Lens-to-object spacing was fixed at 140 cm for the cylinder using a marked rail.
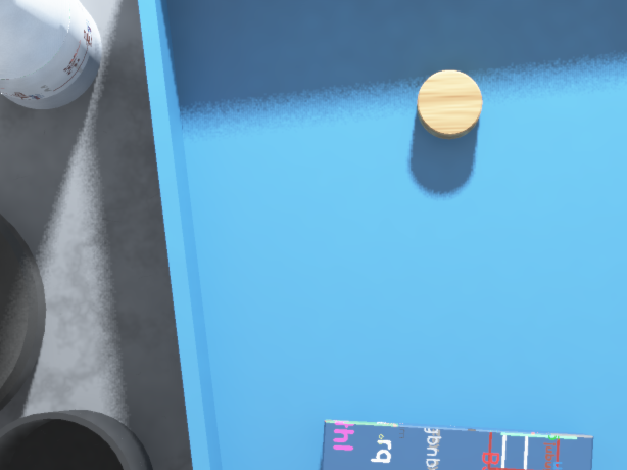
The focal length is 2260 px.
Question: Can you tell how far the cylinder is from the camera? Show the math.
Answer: Depth: about 140.0 cm, as given
So the depth is 140.0 cm.
